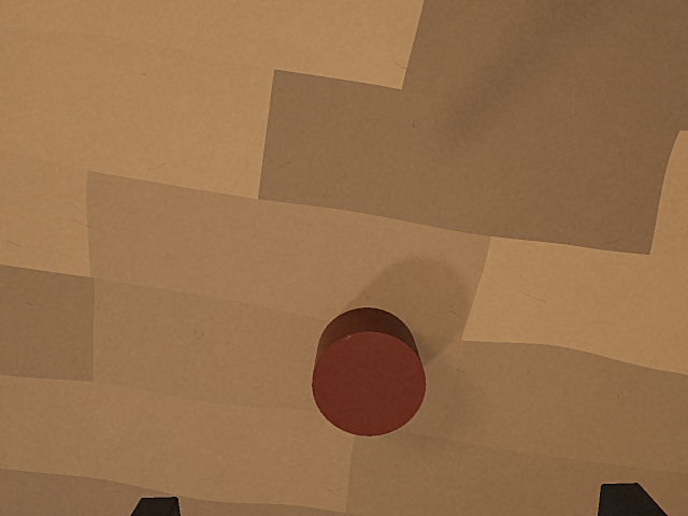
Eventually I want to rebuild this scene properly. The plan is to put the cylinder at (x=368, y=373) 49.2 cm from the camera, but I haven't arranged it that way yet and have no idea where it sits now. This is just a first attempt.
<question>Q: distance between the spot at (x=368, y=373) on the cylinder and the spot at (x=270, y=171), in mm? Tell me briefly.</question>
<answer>Approximately 78 millimeters.</answer>
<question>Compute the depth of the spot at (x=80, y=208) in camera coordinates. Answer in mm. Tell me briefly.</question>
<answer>About 177 millimeters.</answer>
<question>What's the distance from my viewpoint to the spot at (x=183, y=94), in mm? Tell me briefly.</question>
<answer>I'd estimate 167 millimeters.</answer>
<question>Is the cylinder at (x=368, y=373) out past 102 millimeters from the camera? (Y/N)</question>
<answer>Y.</answer>
